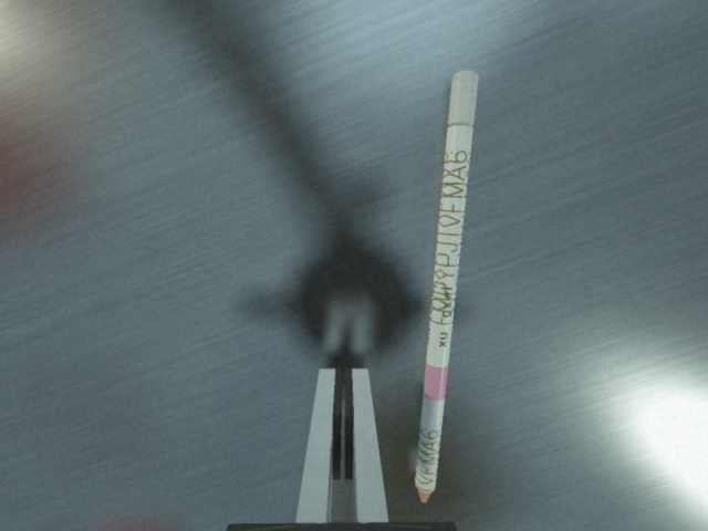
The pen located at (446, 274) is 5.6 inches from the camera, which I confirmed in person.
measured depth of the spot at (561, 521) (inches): 7
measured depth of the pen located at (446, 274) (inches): 5.6
